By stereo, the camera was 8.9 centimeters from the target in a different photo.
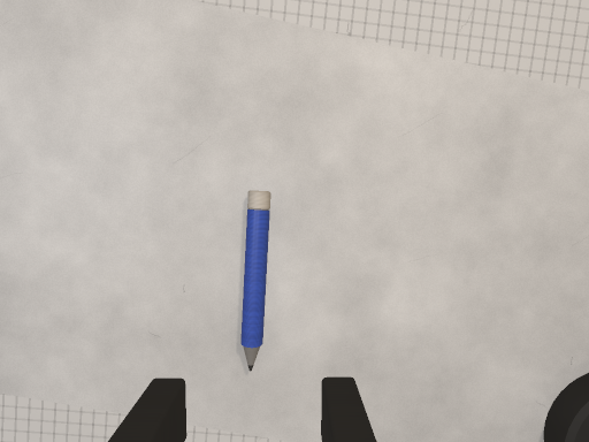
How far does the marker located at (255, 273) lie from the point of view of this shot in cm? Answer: 20.8 centimeters, roughly.
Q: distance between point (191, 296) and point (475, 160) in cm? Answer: Approximately 20.2 centimeters.
